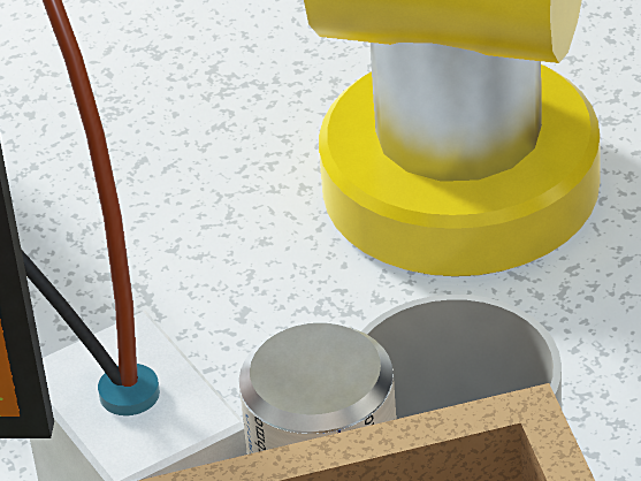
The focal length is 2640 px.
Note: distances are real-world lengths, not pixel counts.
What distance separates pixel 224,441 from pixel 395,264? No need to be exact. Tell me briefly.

Straight-line distance, pixel 224,441 to pixel 395,264: 0.22 meters.

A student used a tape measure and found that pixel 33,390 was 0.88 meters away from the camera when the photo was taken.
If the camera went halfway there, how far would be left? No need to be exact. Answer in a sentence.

That would be 0.44 meters.

